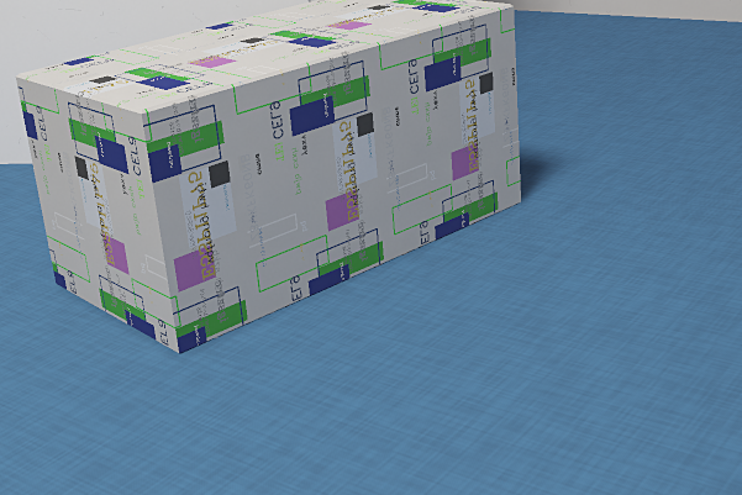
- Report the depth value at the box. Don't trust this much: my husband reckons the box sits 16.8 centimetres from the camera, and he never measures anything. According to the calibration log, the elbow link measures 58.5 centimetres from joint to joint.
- 30 centimetres
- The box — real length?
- 14.9 centimetres
